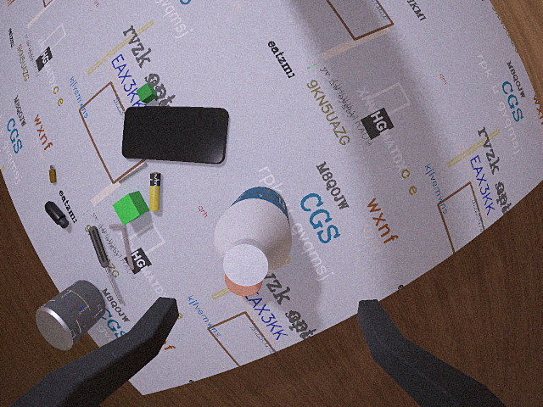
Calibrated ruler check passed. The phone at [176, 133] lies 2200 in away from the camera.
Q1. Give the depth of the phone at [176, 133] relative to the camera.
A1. 2200 in can't be right. It looks like about 13.3 in.

